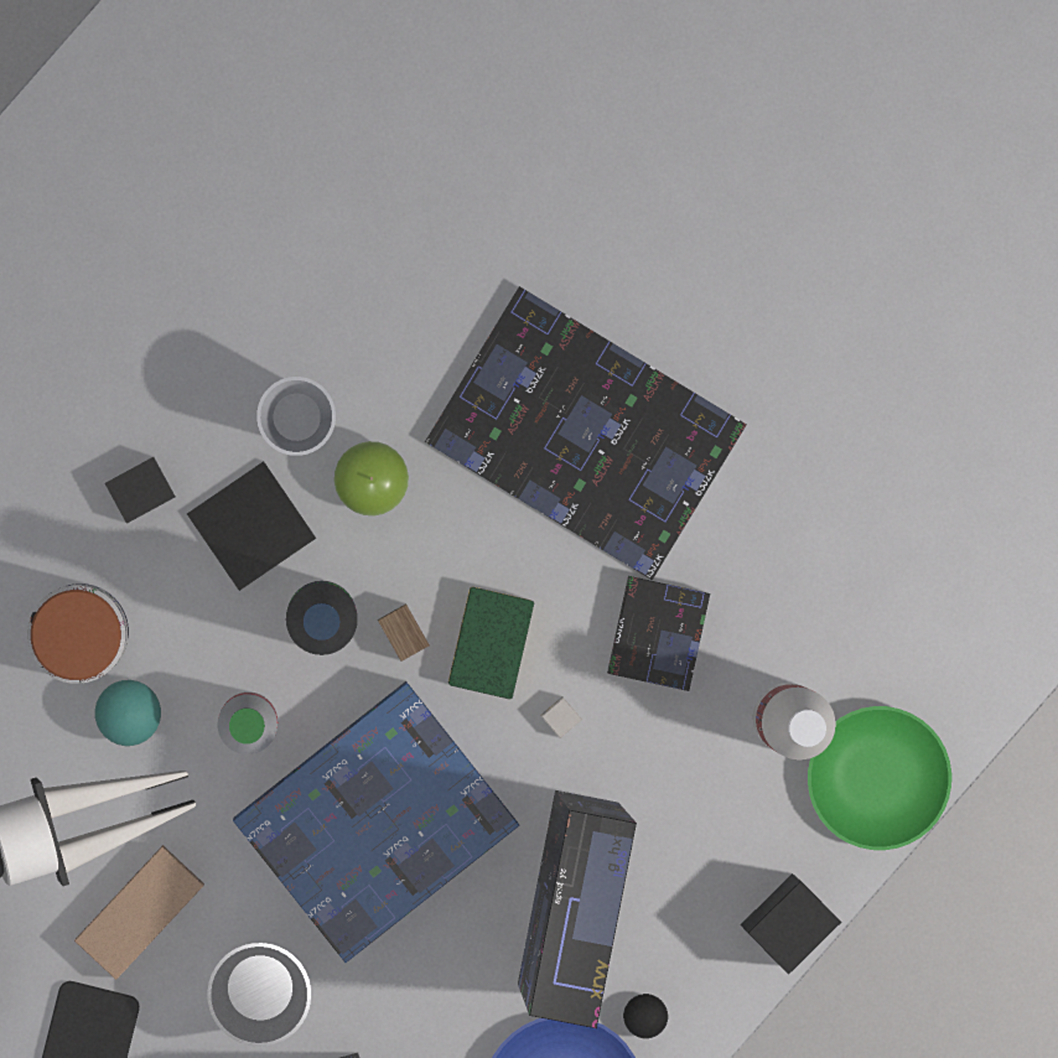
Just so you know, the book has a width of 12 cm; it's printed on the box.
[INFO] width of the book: 12 cm
